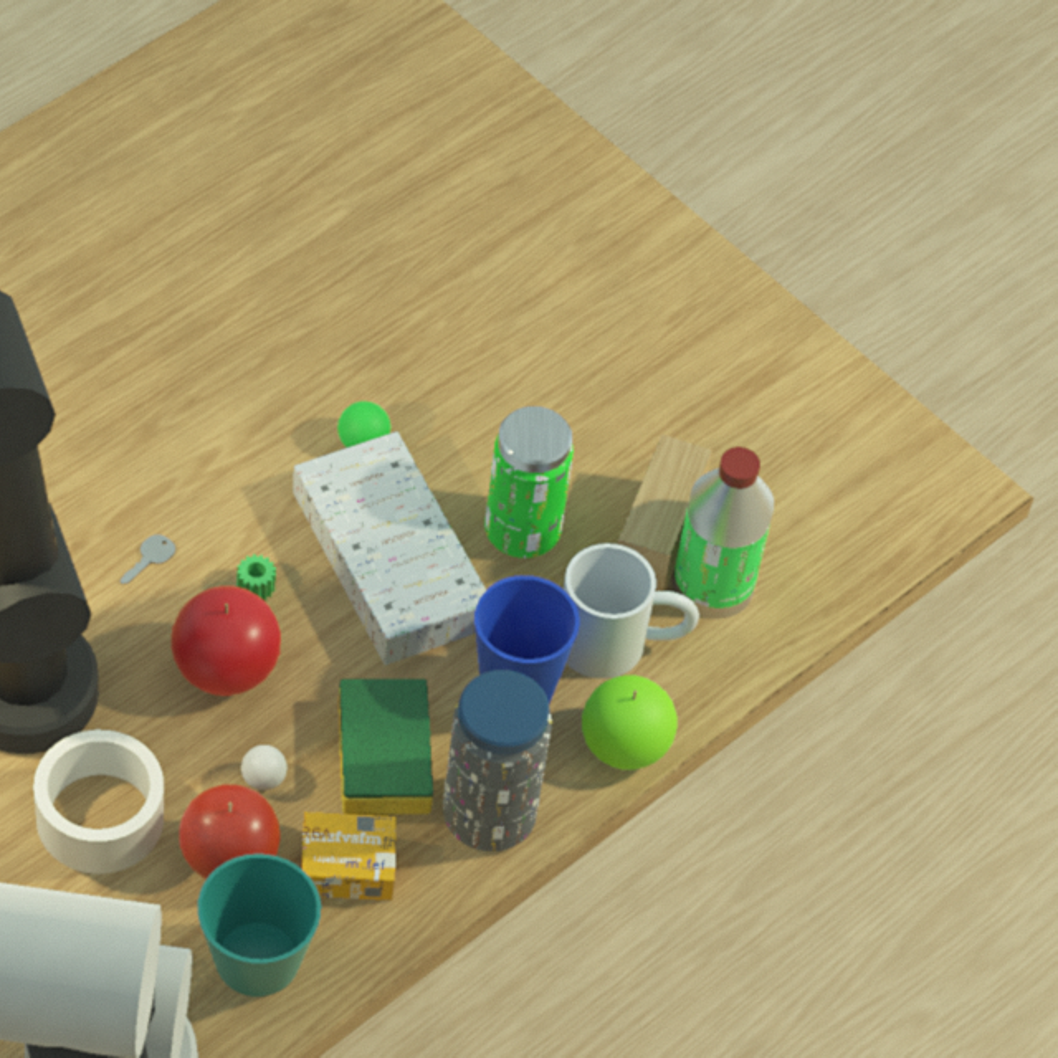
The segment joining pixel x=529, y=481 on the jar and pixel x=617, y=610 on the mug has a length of 0.14 m.
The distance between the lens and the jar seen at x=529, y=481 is 2.6 m.
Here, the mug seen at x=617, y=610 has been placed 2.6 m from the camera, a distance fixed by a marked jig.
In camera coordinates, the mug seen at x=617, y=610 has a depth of 2.6 m.
